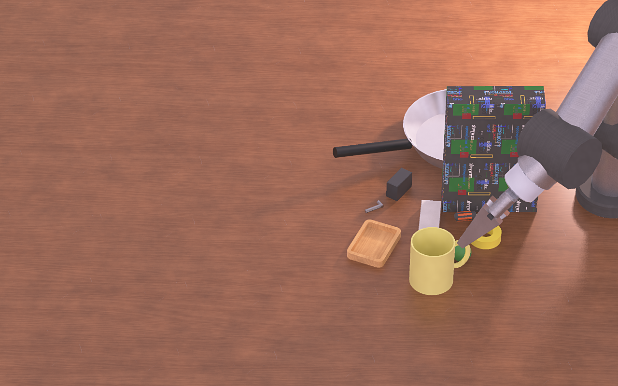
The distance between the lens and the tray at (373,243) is 511 centimetres.
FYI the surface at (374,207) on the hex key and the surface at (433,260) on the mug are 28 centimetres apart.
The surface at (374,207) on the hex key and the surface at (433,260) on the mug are 28 centimetres apart.
